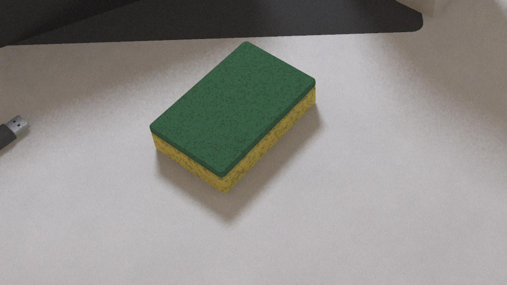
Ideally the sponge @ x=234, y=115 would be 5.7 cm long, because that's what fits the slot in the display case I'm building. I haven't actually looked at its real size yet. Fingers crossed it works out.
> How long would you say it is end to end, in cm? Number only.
10.5
